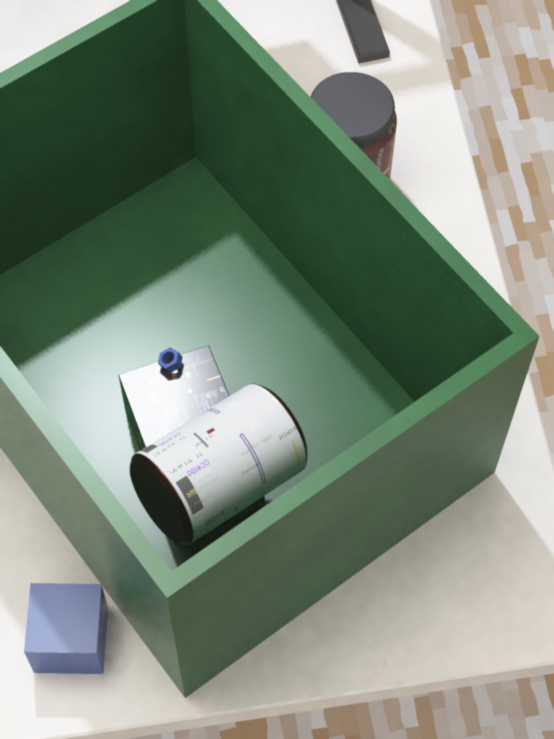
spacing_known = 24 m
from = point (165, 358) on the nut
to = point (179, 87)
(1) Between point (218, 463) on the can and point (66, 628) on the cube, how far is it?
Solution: I get 16.6 centimetres.
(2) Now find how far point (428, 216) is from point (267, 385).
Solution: Looks like 21.8 centimetres.
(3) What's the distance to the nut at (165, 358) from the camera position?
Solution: I'd say 114.1 centimetres.
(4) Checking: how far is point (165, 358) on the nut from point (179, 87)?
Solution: I think there's been a mix-up: it looks like 23.5 centimetres, not 24 m.
